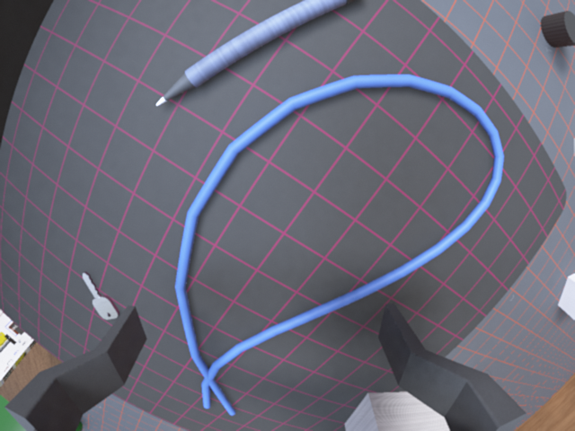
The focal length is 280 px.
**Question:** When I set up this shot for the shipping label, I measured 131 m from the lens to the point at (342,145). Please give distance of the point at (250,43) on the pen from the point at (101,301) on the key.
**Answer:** Around 180 mm.

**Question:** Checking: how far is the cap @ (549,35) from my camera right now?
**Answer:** 99 mm or so.

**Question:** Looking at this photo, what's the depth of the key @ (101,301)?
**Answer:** About 157 mm from the camera.

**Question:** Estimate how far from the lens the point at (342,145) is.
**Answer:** About 131 mm, going by the photo. Is 131 m a typo?

